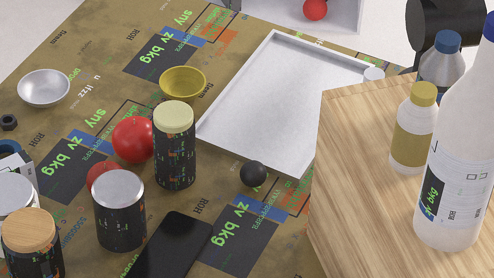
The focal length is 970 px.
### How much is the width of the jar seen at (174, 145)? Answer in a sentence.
For the jar seen at (174, 145), the width is 63 mm.

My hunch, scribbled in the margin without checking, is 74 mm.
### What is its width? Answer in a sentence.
The jar seen at (174, 145) measures 63 mm across.

